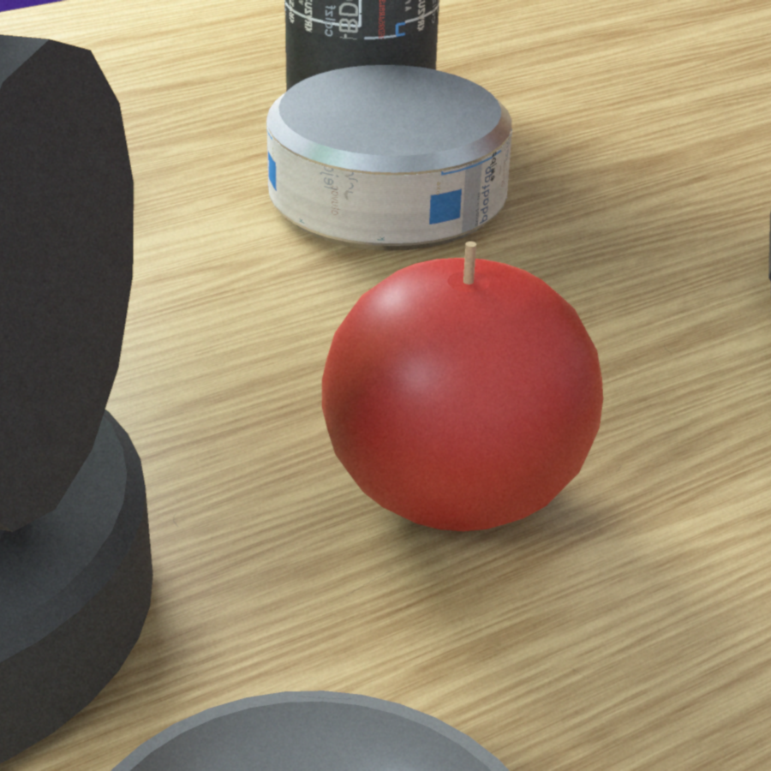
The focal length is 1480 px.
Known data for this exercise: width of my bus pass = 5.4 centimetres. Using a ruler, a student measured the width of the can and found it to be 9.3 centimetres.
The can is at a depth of 54.2 centimetres.
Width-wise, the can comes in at 9.3 centimetres.
